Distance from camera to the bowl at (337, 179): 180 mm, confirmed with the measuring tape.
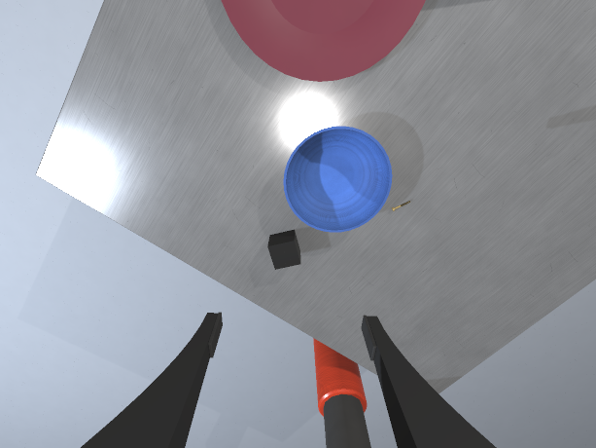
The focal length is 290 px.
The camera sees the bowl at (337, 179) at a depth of 180 mm.
